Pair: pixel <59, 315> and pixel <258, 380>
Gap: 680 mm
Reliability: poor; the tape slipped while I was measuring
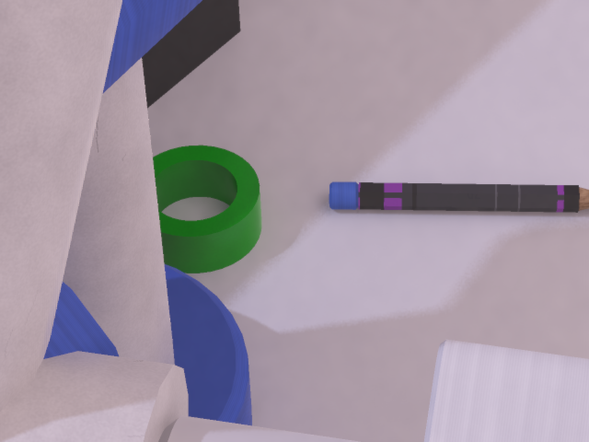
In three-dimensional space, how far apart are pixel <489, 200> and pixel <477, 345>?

245 mm

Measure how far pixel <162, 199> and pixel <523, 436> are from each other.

289 mm

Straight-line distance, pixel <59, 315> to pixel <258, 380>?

196 mm

